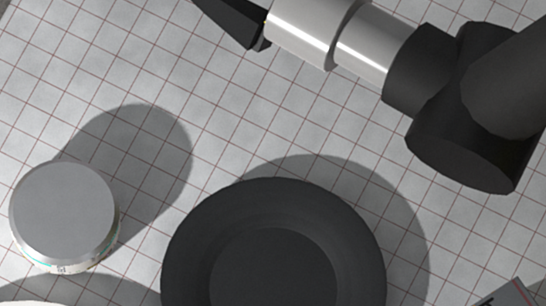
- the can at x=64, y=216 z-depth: 2.48 metres
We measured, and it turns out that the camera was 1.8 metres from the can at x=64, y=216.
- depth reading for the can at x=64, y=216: 1.8 metres
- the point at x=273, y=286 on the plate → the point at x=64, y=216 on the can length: 0.12 metres
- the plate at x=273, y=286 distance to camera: 1.81 metres
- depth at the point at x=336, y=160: 1.84 metres
